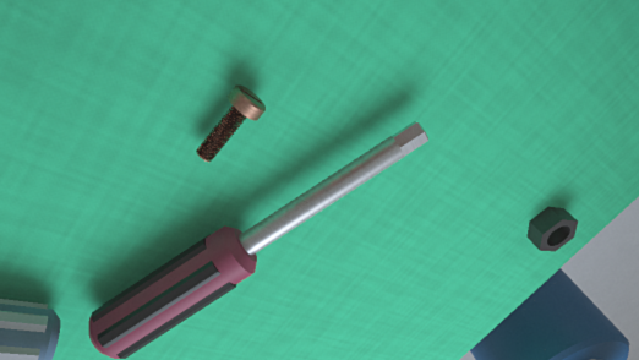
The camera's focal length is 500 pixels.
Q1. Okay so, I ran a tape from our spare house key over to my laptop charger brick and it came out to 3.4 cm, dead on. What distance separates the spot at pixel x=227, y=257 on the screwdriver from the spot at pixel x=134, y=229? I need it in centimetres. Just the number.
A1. 3.4

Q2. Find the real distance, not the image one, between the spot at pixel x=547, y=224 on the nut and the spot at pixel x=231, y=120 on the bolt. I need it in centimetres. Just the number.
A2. 16.1

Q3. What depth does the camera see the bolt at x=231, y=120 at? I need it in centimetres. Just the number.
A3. 15

